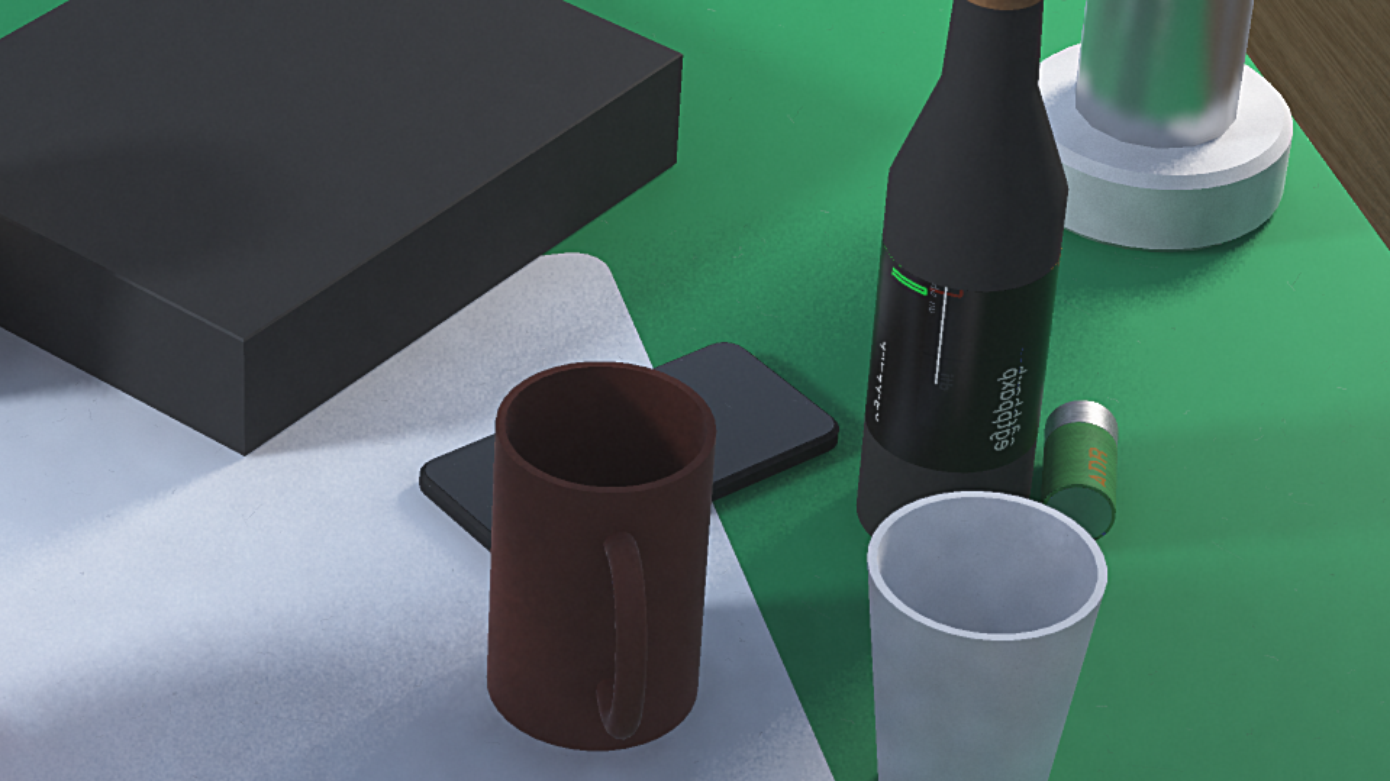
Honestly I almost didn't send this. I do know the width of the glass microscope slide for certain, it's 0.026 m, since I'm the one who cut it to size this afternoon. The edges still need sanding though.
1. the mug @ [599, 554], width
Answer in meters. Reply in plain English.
roughly 0.07 m
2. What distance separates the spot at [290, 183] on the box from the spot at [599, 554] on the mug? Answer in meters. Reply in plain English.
Roughly 0.28 m.
